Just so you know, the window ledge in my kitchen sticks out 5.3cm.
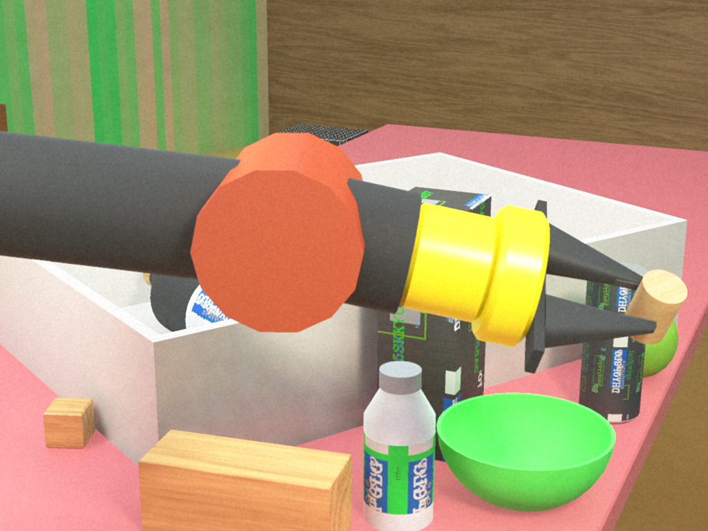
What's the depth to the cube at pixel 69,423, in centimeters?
95cm.
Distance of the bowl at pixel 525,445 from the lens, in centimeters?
93.1cm.
